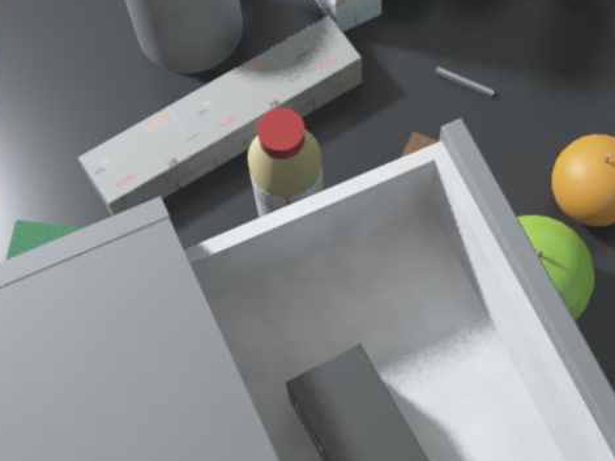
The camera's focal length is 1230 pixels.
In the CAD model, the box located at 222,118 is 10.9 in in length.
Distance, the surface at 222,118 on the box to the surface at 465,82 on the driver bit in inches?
9.5 in
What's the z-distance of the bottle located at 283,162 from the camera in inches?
40.3 in.
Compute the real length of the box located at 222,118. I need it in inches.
10.9 in.
